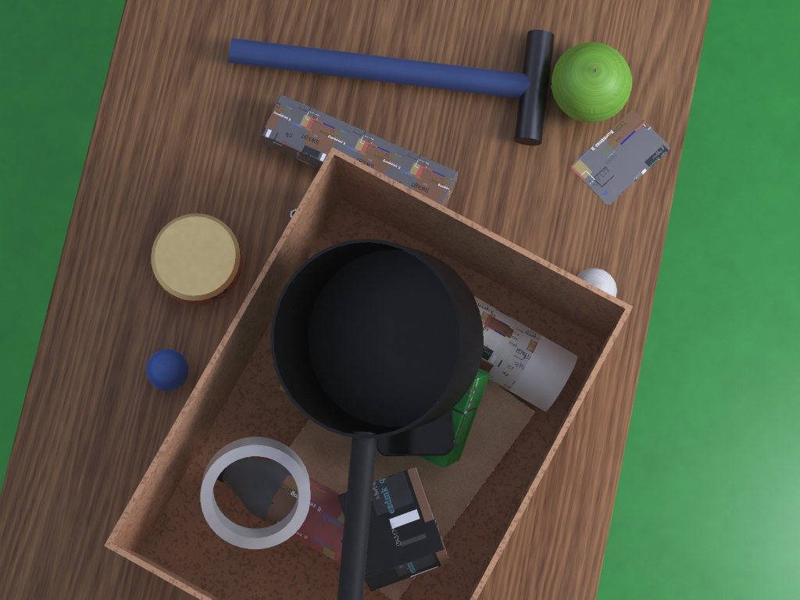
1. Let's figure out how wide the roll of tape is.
0.1 m
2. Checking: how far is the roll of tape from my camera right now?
1.66 m
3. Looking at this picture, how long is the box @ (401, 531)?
0.09 m
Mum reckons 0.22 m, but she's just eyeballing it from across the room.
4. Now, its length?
0.09 m
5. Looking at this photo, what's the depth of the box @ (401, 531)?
1.63 m
